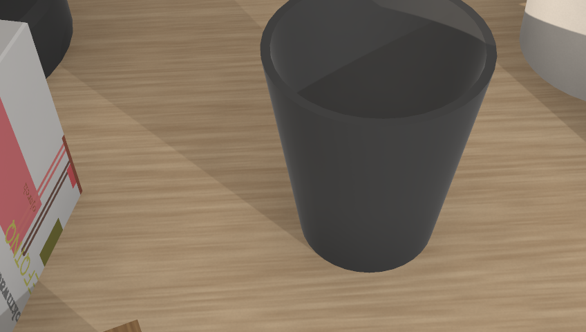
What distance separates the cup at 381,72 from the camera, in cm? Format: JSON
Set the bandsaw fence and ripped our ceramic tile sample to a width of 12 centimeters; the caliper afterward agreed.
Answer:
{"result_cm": 28.9}
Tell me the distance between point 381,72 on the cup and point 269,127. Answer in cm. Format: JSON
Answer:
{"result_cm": 6.8}
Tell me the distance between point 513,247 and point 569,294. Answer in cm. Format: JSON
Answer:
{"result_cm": 2.6}
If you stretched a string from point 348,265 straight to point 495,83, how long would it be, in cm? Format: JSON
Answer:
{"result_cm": 12}
